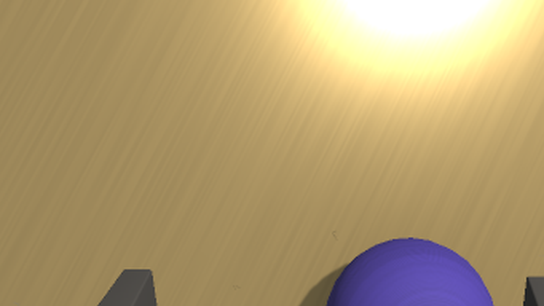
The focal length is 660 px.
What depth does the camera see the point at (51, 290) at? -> 21.1 cm
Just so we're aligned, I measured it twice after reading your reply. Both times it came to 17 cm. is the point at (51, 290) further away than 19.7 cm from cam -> No
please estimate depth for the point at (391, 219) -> 17.5 cm
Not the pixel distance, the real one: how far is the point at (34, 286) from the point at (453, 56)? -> 12.2 cm
